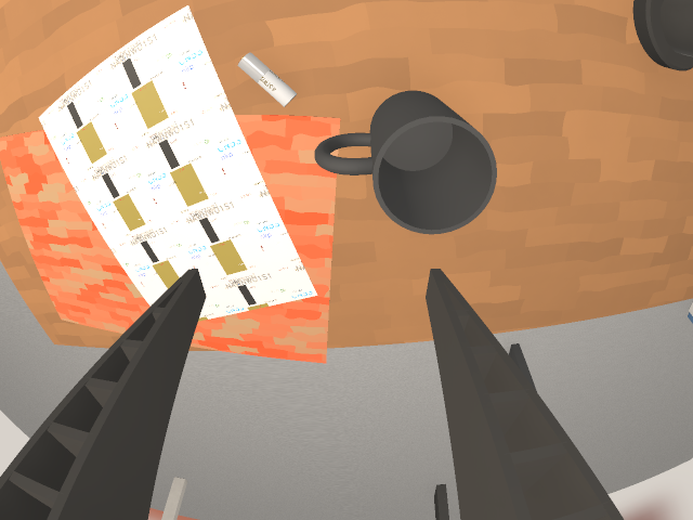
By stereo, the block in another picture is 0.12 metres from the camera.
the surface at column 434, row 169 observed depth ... 0.27 metres
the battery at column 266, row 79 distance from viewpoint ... 0.24 metres
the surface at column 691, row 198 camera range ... 0.27 metres
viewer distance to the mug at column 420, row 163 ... 0.28 metres
